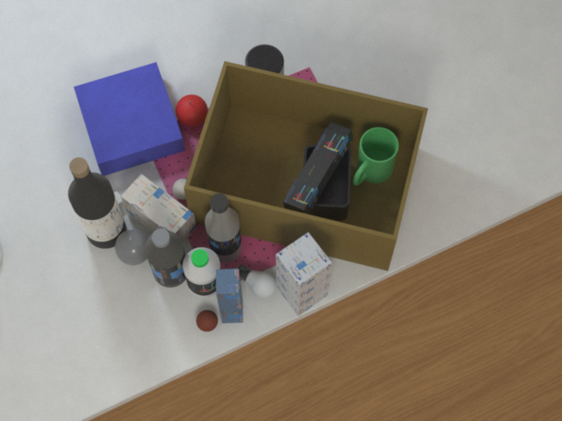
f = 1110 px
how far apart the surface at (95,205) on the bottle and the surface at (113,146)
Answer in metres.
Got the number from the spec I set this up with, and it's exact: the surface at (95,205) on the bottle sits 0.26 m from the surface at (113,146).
0.26 m
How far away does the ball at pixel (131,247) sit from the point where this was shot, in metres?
Approx. 2.36 m
